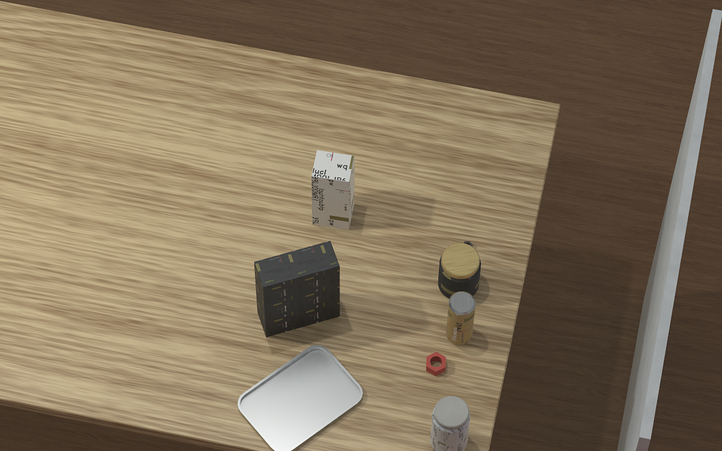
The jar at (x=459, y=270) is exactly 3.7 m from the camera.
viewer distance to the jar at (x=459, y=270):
3.7 m
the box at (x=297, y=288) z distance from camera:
3.62 m
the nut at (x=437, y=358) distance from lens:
3.7 m
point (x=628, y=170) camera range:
4.65 m
